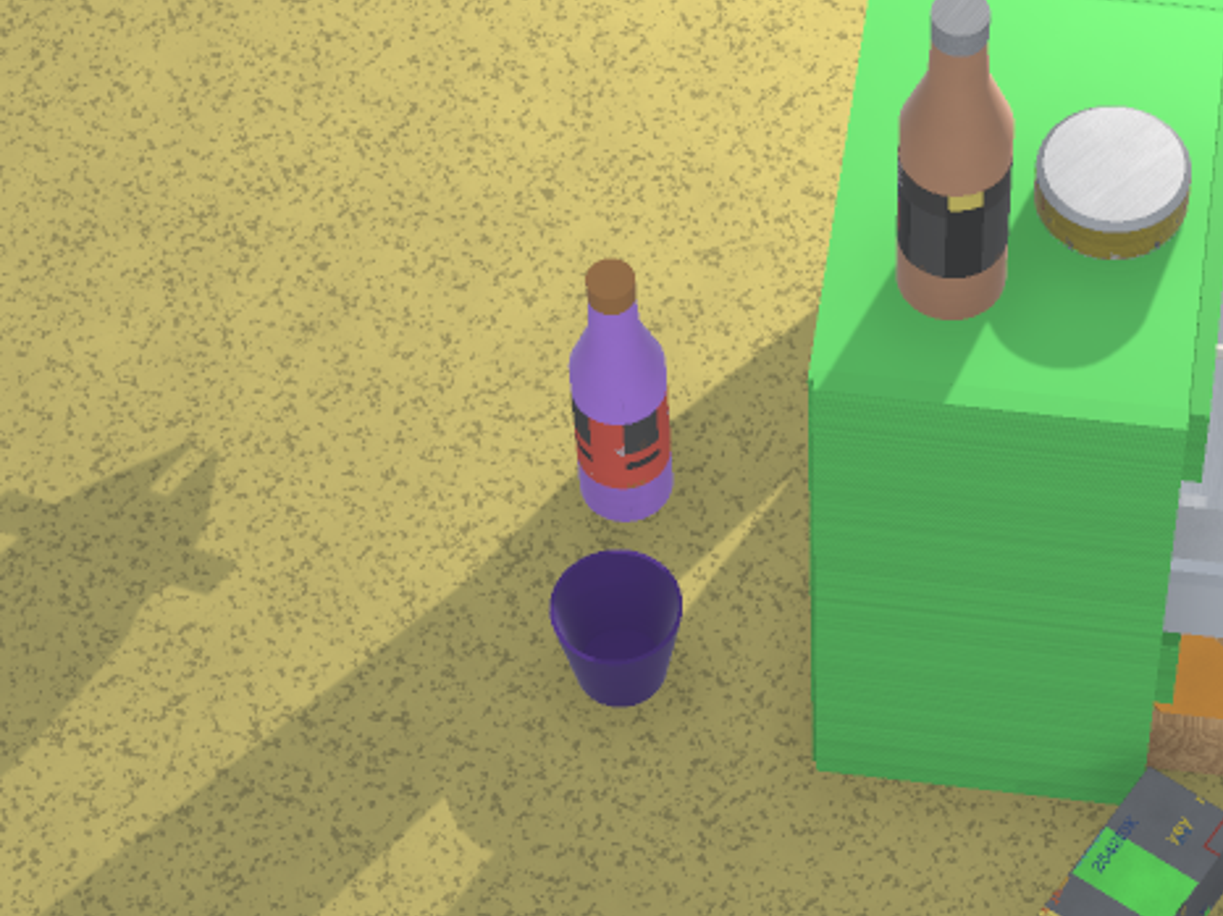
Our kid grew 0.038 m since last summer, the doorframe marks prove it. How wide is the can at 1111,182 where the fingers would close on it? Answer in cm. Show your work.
Depth ≈ 235.4 cm
Endpoints: (1035, 182), (1190, 182)
Apparent size = 1190 − 1035 = 155 px
Focal length ≈ 4340 px
True size = depth × apparent size ÷ focal length = 235.4 × 155 ÷ 4340 = 8.4 cm
